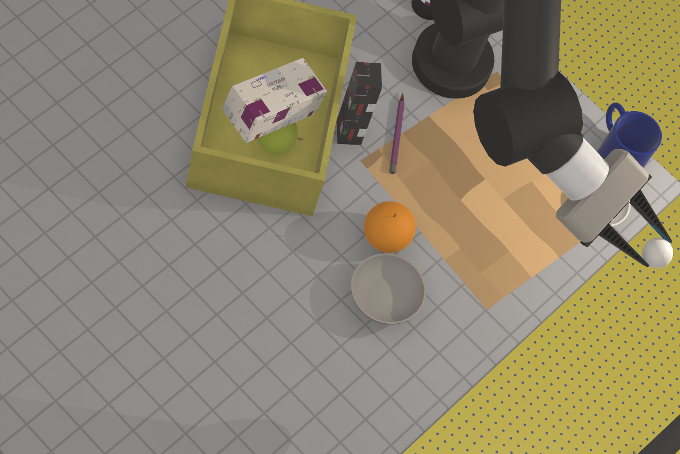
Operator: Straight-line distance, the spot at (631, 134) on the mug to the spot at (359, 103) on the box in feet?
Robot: ~1.6 feet
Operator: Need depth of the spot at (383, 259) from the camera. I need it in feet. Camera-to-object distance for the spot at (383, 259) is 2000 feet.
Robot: I think there's been a mix-up: it looks like 8.1 feet, not 2000 feet.
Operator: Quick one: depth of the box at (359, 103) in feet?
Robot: ~8 feet
